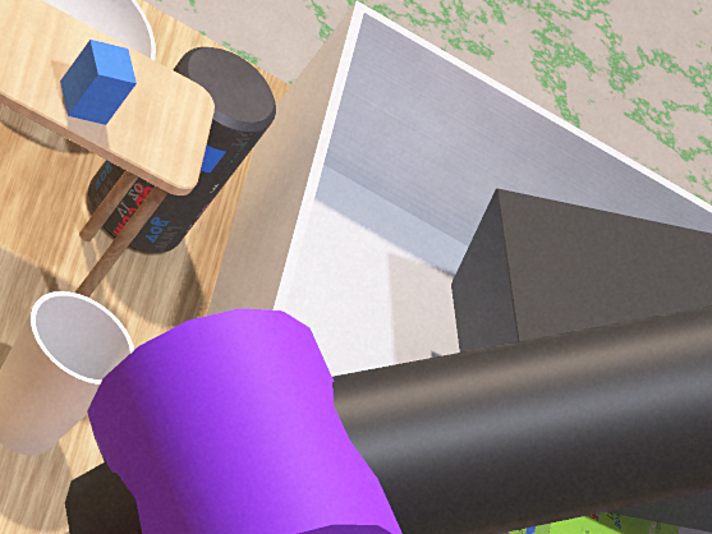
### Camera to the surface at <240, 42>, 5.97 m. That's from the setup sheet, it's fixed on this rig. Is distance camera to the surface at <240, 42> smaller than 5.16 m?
nope

